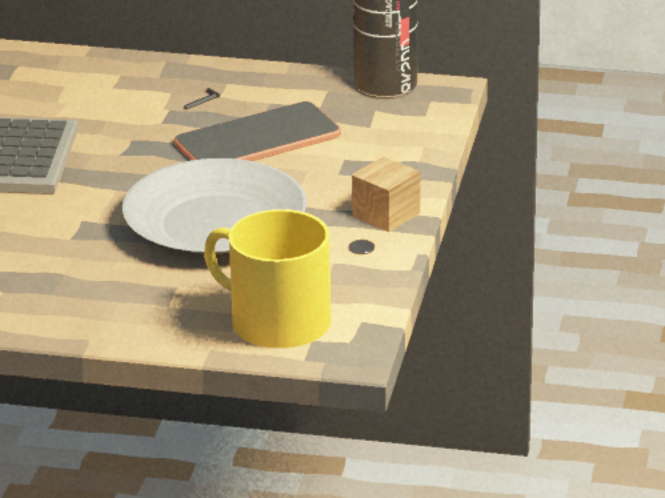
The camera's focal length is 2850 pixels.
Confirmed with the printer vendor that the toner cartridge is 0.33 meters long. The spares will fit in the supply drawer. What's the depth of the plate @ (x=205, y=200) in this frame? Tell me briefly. About 2.78 meters.
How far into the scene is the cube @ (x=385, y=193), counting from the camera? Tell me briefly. Roughly 2.71 meters from the viewpoint.
